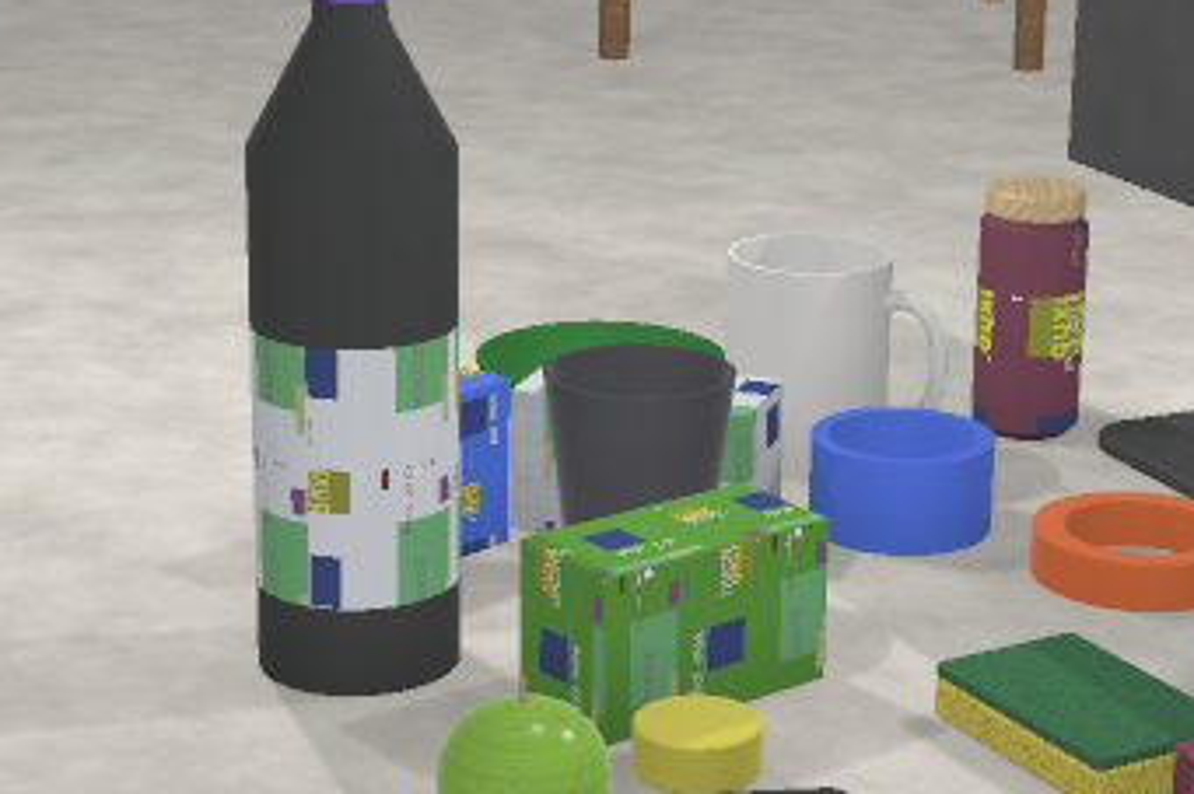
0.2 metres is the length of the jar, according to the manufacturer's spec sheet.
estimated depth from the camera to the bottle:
1.65 metres
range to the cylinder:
1.59 metres
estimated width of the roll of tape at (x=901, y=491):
0.12 metres
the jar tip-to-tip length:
0.2 metres
